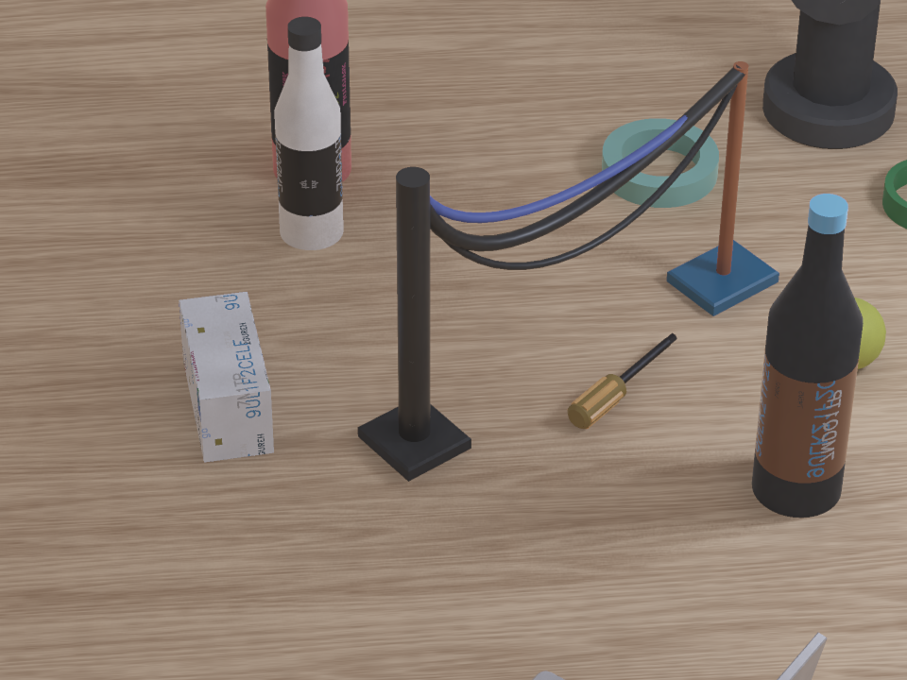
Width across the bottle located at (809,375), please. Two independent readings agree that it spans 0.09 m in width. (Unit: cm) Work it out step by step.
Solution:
Actual size = 9.0 cm (from the question)
There's nothing to calculate: the width is 9.0 cm.
